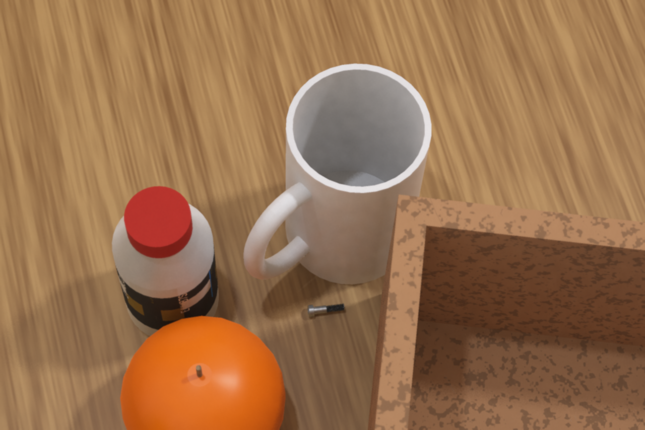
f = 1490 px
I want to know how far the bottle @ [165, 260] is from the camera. 67.4 cm
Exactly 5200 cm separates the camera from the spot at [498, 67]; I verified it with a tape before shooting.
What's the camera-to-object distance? About 81.8 cm, going by the photo. Is 5200 cm a typo?
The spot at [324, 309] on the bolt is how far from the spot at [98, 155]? 14.9 cm
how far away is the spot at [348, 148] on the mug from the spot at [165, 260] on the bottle 13.4 cm
